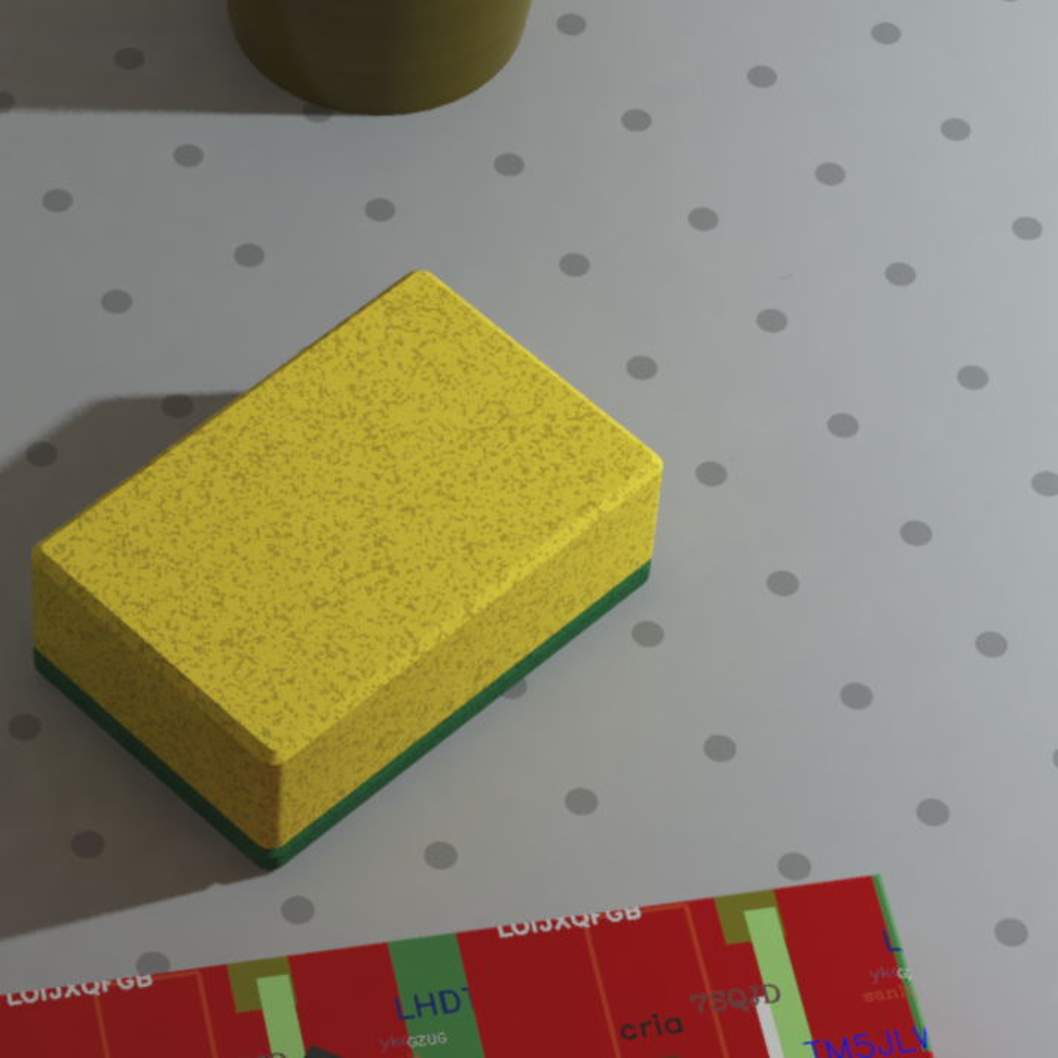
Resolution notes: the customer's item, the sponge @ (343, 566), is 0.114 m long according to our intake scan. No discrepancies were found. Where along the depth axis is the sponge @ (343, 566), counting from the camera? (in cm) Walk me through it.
True size ≈ 11.4 cm (your figure)
Endpoints: (115, 739), (568, 385)
Apparent size = sqrt((568 - 115)^2 + (739 - 385)^2) = 575 px
Focal length ≈ 5470 px
Distance = focal length * true size / apparent size = 5470 * 11.4 / 575 = 108.4 cm
